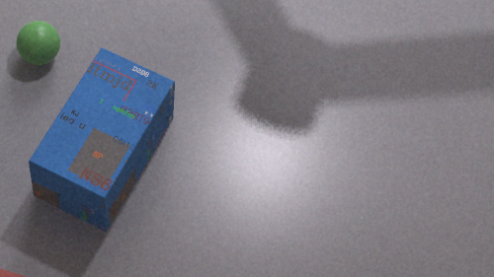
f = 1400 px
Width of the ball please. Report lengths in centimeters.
Approximately 3.9 cm.
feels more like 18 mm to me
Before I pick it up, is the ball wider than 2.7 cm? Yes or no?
Yes
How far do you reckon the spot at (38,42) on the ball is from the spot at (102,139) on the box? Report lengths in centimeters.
roughly 13 cm
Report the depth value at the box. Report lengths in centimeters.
It's about 115.4 cm away.
